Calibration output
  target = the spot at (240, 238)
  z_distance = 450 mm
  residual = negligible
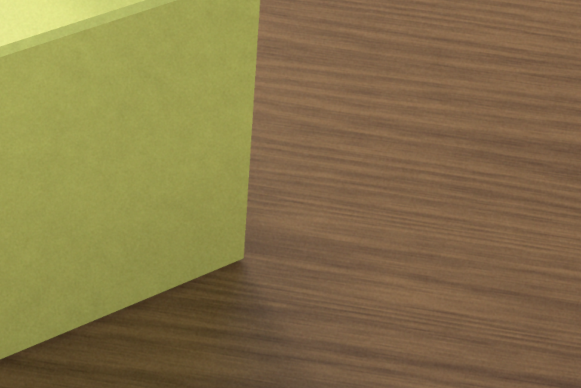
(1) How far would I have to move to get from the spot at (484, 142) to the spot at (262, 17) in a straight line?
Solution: 116 mm
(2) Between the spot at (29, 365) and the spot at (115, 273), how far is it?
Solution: 43 mm
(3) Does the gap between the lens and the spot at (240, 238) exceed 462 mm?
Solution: no
